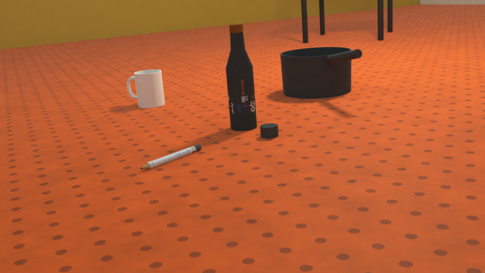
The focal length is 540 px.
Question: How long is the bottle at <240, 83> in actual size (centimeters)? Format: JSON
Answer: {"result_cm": 23.2}

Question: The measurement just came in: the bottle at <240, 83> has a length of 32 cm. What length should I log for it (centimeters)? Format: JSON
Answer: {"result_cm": 32}

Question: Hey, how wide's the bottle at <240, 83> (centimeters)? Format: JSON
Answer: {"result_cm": 8}

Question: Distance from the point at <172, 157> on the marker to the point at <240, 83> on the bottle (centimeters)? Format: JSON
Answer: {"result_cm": 34.4}

